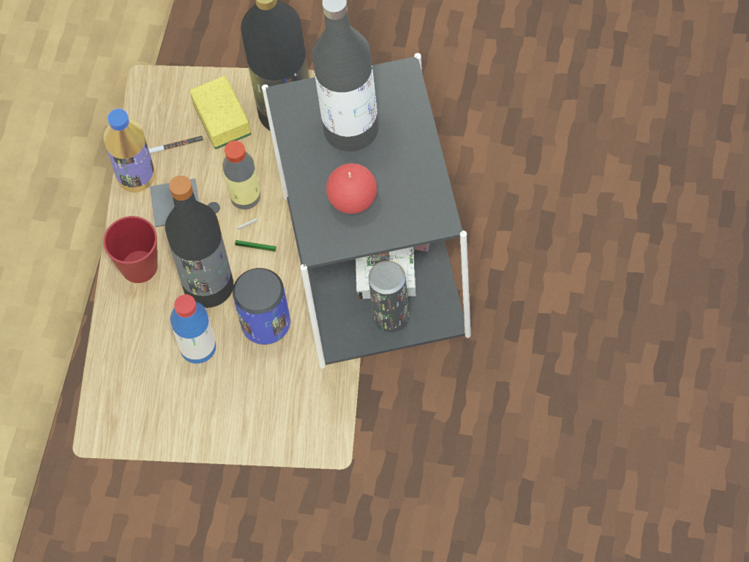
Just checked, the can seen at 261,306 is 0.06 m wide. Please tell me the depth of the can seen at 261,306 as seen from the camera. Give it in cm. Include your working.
Actual span = 6.0 cm (given)
Endpoints: (237, 311), (286, 300)
Span in the image = √((286 - 237)² + (311 - 300)²) = 50 px
Focal length ≈ 2130 px
Distance from the camera = focal length × actual span / span in the image = 2130 × 6.0 / 50 = 255.6 cm
